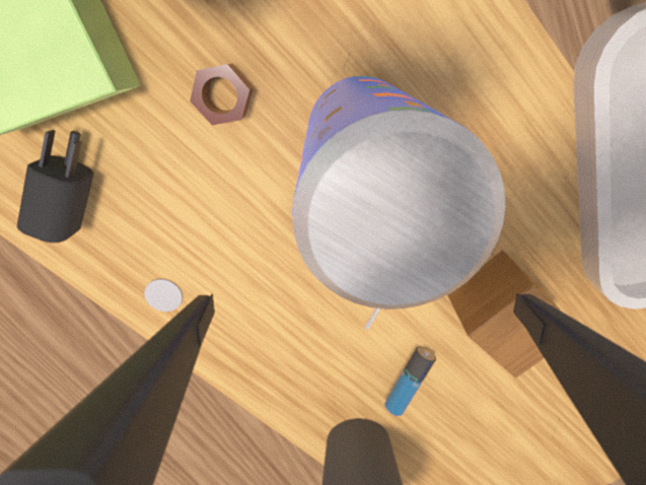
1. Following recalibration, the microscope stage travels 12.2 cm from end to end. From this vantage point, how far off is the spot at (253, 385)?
29.8 cm
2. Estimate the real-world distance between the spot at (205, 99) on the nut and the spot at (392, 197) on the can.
14.5 cm
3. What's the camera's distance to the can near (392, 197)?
10.2 cm
